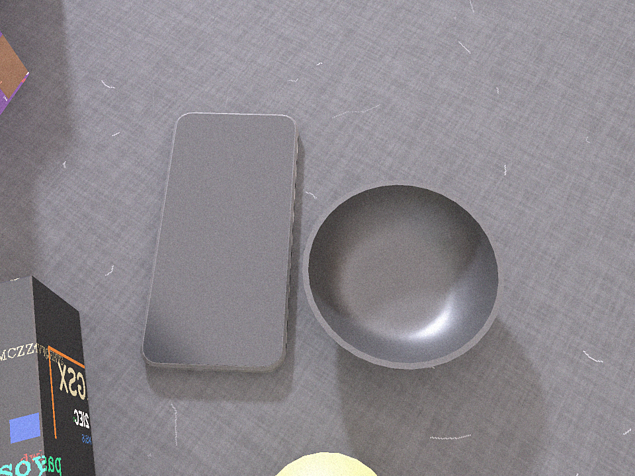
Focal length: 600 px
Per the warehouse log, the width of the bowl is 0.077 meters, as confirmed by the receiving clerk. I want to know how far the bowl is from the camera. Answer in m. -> The camera is 0.252 meters from the bowl.
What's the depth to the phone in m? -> That's 0.255 meters.
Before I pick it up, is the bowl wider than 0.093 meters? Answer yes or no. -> No.
